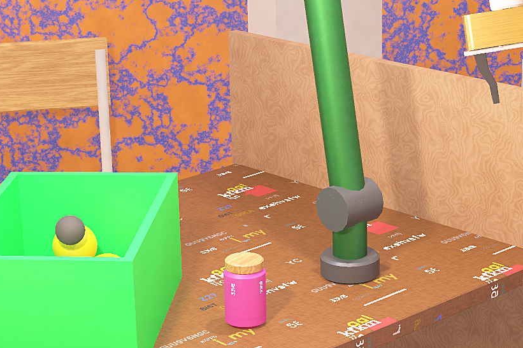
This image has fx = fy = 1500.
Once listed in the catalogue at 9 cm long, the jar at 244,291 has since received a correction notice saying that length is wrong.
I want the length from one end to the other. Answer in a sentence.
The true length of the jar at 244,291, not its pixel size, is 11 cm.
